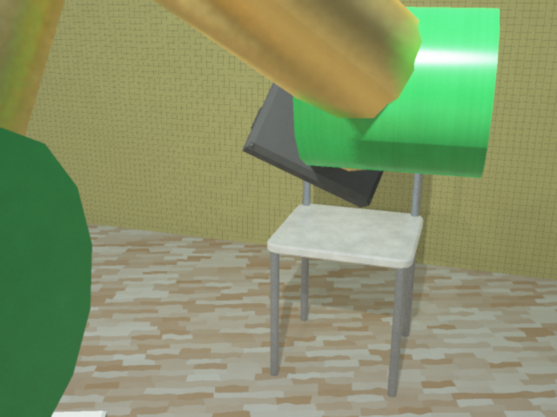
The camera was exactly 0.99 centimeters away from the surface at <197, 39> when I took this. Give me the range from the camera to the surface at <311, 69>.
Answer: 26.7 centimeters
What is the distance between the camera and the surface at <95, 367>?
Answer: 210.8 centimeters
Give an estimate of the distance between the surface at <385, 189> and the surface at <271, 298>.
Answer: 108.1 centimeters
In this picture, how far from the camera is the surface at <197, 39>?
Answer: About 290.1 centimeters, going by the photo. Is 0.99 centimeters a typo?
